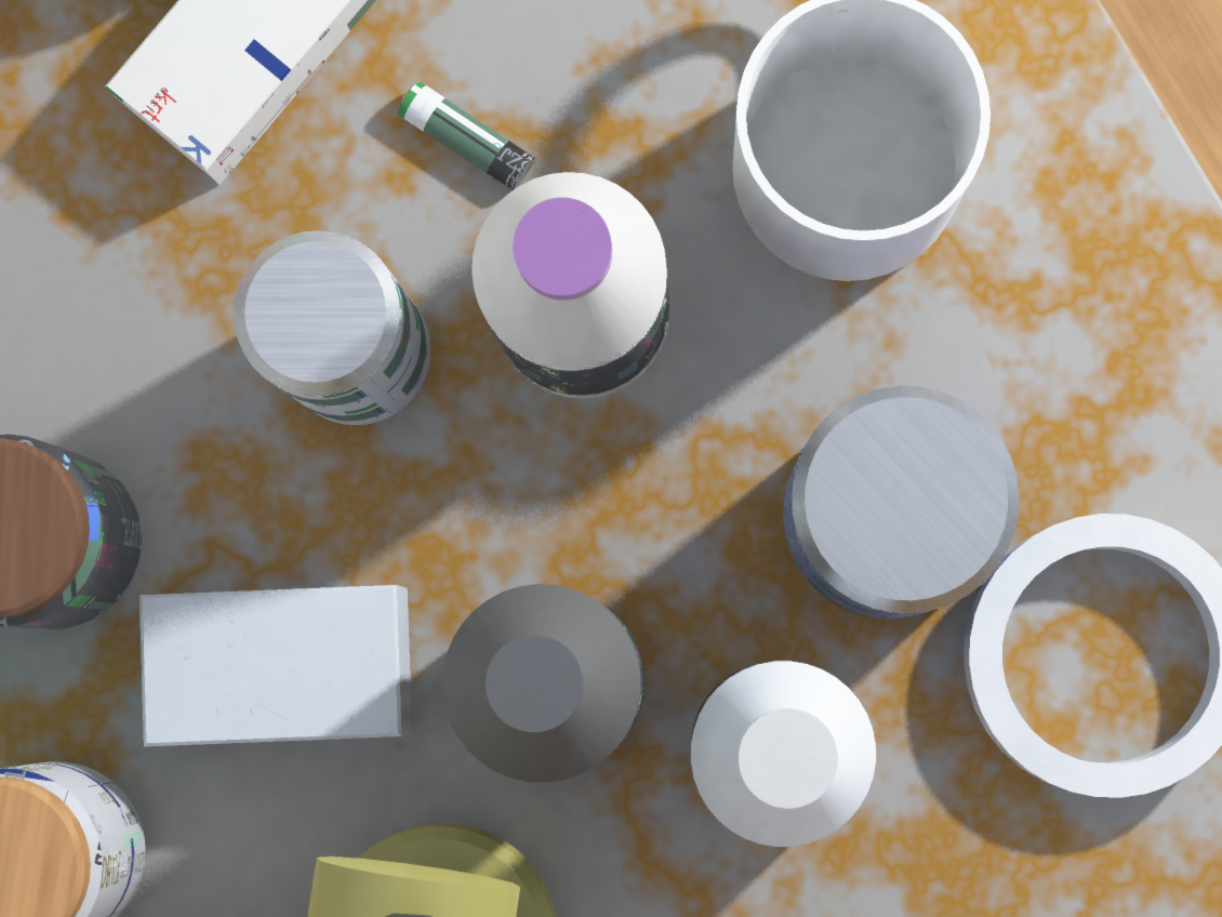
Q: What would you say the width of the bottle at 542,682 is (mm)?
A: 63
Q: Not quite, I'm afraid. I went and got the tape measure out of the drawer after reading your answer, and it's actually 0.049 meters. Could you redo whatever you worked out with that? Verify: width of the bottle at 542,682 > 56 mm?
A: no
